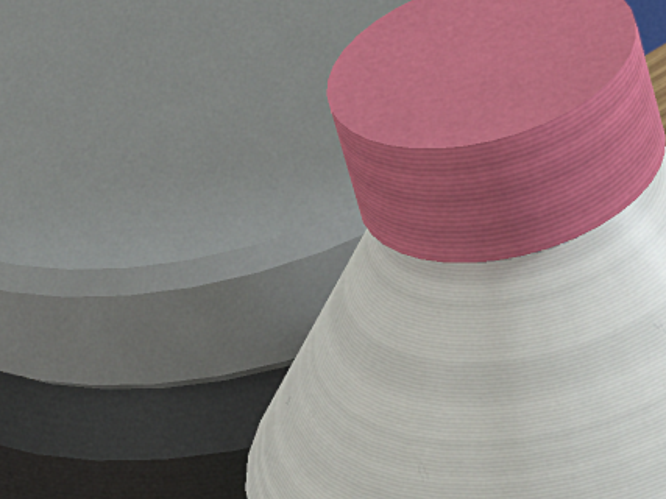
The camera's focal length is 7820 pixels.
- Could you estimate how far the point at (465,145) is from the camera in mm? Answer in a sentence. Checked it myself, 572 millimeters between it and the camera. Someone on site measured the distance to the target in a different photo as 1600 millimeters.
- The camera is separated from the point at (465,145) by 572 millimeters.
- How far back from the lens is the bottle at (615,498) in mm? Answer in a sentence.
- The z-distance from the camera to the bottle at (615,498) is 577 millimeters.
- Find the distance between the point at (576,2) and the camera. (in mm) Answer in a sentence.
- Seen from the camera, the point at (576,2) lies at a depth of 585 millimeters.
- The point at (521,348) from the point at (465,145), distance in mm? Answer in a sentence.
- Measured point to point, the point at (521,348) and the point at (465,145) are 17 millimeters apart.
